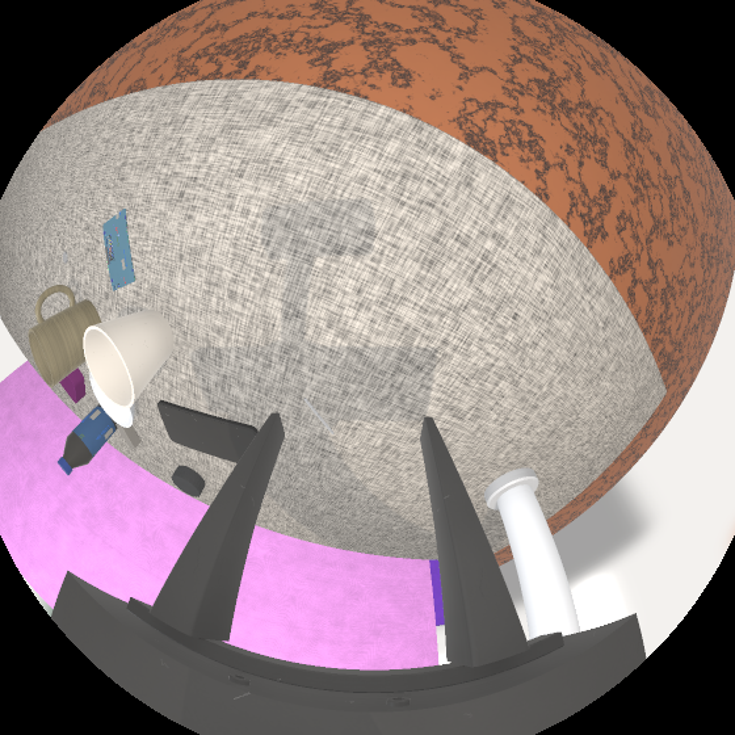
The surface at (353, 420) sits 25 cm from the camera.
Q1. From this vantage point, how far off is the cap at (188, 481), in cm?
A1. 29.9 cm from the camera.

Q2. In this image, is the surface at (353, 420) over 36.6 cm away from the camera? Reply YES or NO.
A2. NO

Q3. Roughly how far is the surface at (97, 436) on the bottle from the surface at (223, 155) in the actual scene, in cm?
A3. I get 43.9 cm.

